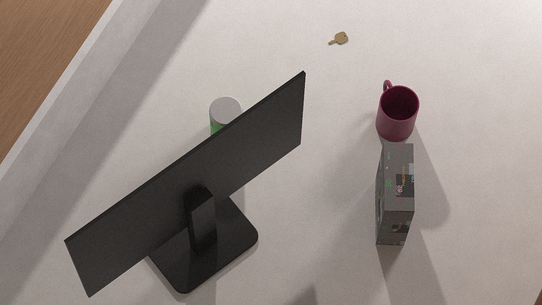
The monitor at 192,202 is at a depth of 2.56 meters.
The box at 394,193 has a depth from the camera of 2.65 meters.
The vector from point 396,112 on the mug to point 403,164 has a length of 0.3 meters.
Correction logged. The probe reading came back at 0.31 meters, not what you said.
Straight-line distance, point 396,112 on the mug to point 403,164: 0.31 meters.
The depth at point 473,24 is 3.16 meters.
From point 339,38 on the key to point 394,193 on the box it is 0.54 meters.
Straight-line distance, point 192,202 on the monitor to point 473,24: 0.92 meters.
